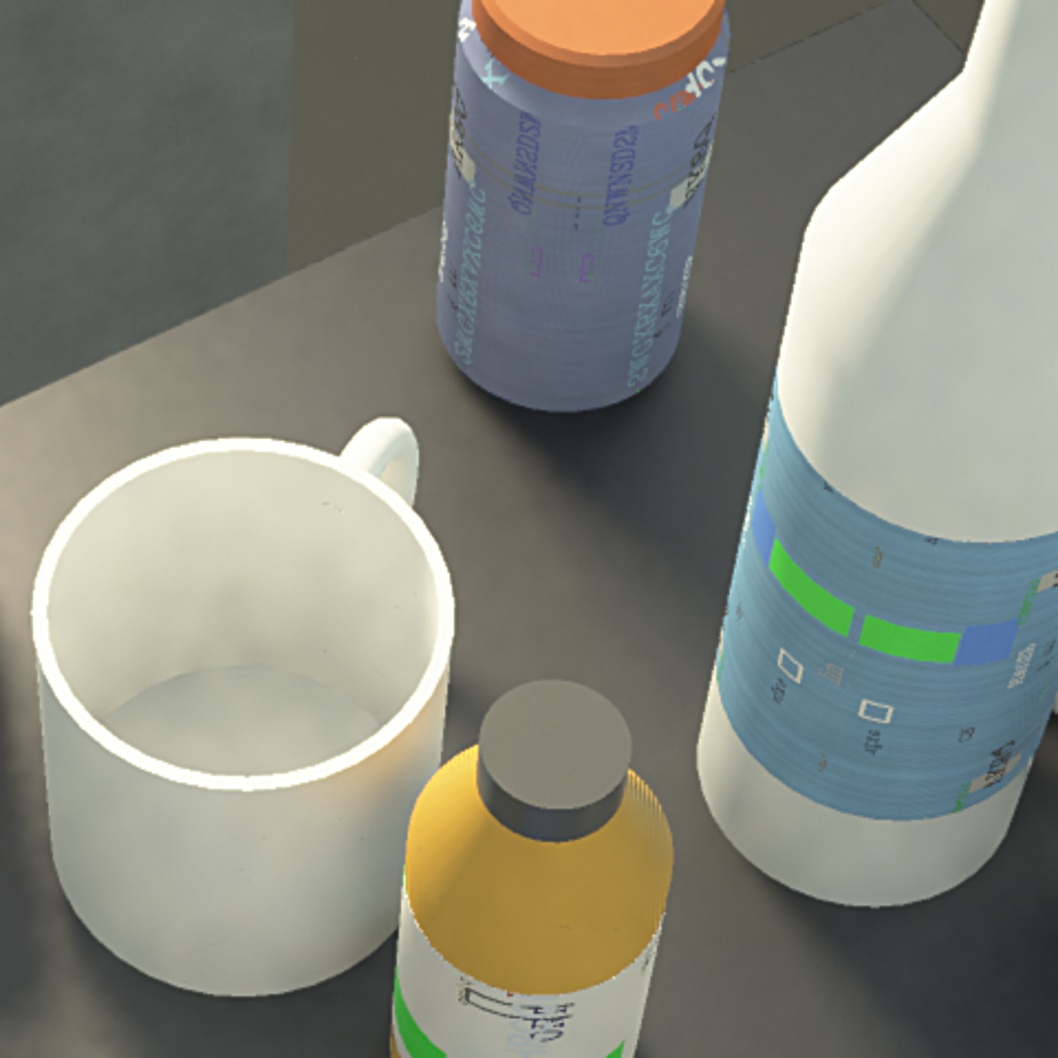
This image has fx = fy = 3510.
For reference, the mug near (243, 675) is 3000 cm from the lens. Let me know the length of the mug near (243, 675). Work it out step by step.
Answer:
3000 cm can't be right, so I'll go by the picture.
Depth ≈ 79.7 cm
Edge pixels: (228, 438), (274, 992)
Apparent span = √((274 - 228)² + (992 - 438)²) = 556 px
True span = depth × apparent span / focal length = 79.7 × 556 / 3510 = 12.6 cm
